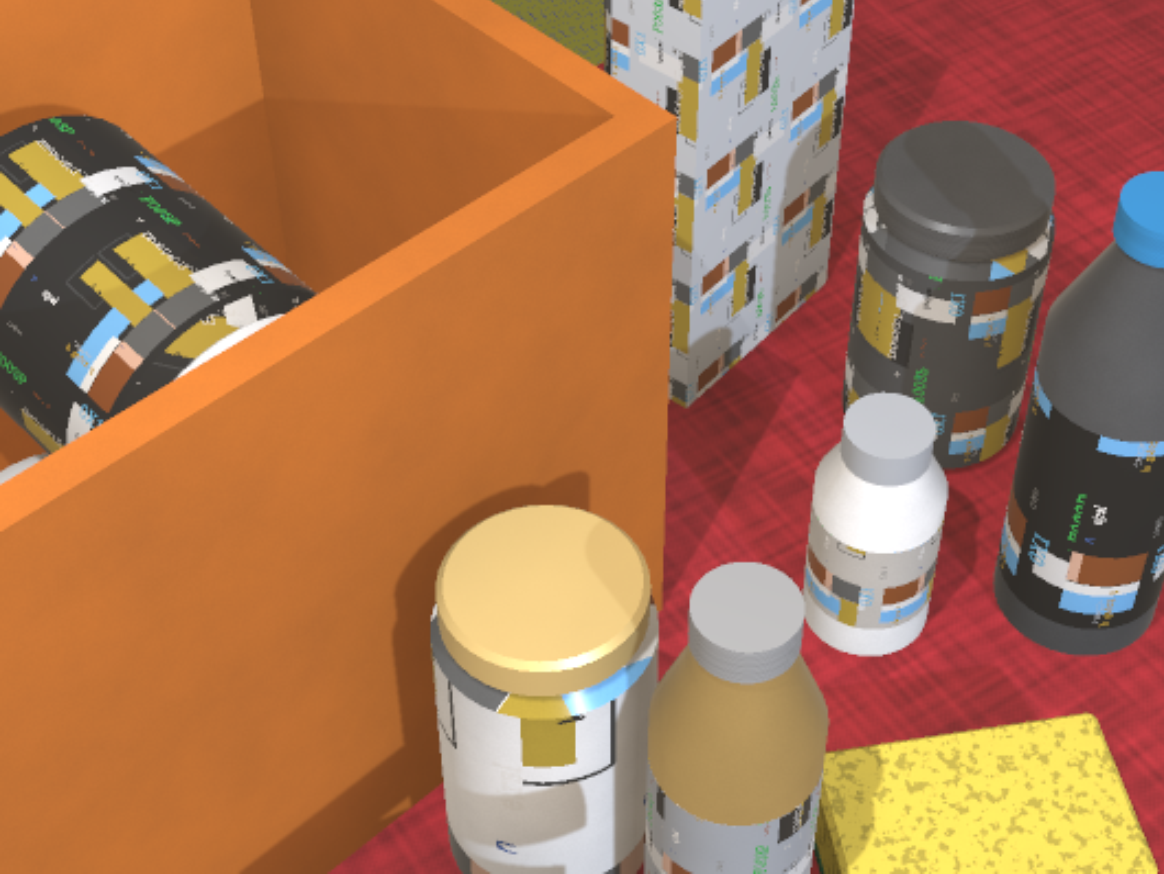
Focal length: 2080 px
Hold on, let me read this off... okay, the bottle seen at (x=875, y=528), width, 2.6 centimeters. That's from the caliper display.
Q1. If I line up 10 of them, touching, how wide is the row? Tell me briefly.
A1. It works out to 26 centimeters.

